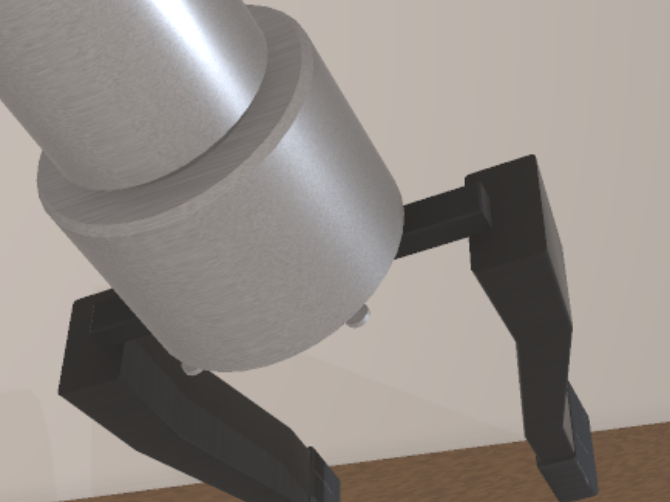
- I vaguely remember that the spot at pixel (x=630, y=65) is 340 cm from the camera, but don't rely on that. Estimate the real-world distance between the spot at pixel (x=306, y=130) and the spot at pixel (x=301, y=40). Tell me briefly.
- Looks like 1.8 cm.
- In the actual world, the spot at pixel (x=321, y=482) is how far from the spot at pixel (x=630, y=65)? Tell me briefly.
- That's roughly 428.7 cm.
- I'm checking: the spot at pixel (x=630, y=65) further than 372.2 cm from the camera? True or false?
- true
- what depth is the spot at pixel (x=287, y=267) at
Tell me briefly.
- Around 24.7 cm.
